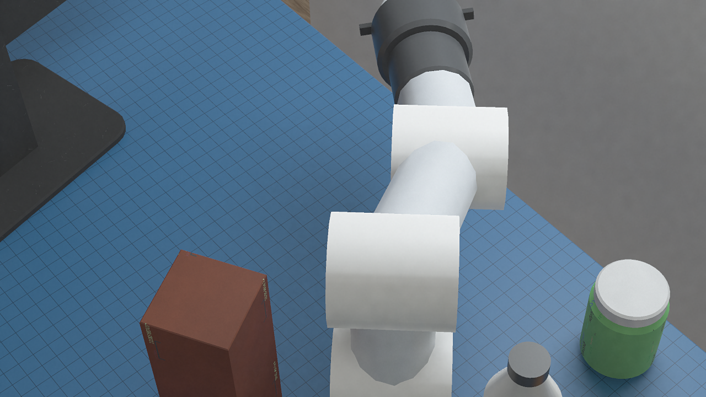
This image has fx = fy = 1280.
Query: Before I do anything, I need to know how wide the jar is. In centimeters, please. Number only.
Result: 6.4
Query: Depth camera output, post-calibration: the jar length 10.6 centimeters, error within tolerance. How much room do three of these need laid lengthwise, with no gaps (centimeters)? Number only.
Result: 31.8
